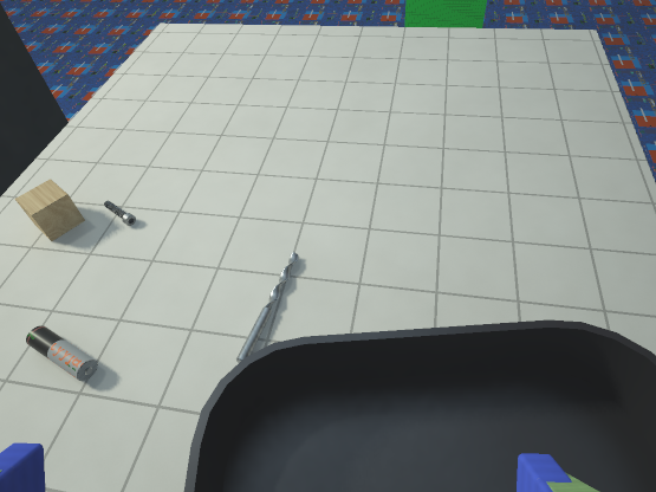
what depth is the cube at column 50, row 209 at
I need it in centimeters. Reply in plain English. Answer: I'd estimate 35.5 centimeters.
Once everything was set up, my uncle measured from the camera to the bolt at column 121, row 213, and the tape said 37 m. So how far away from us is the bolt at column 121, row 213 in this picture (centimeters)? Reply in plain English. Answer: It looks closer to 37.4 centimeters, so I'd double-check that 37 m.
